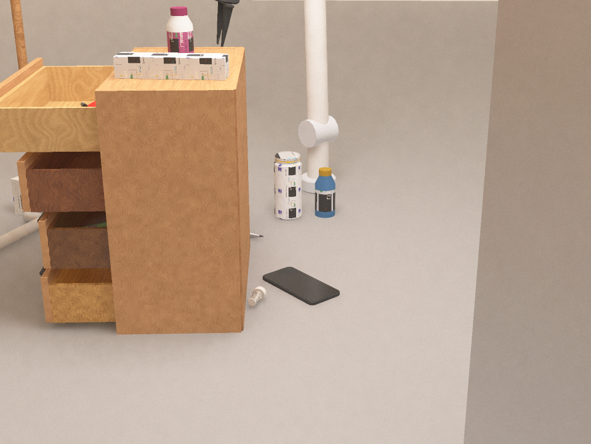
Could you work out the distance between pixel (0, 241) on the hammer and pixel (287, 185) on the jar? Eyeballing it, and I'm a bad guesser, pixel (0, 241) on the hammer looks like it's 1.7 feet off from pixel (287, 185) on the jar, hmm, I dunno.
About 2.1 feet.
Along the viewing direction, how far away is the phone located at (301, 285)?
About 5.4 feet.
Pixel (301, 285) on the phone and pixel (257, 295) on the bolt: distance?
About 0.3 feet.
